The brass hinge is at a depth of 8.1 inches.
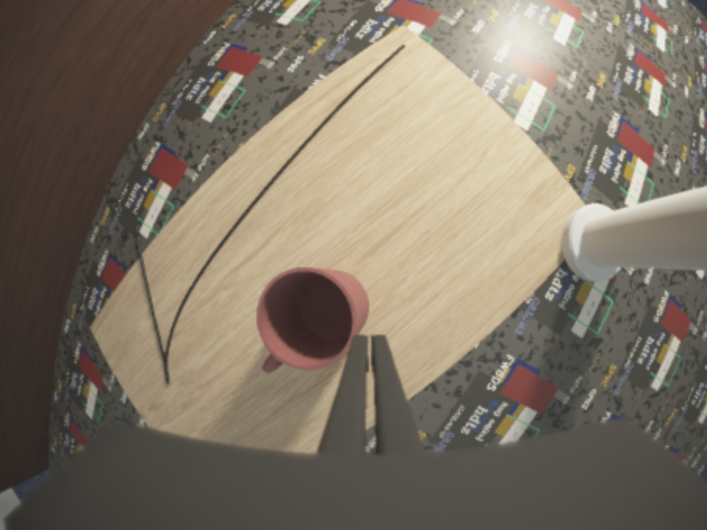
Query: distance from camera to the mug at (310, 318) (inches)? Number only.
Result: 13.7
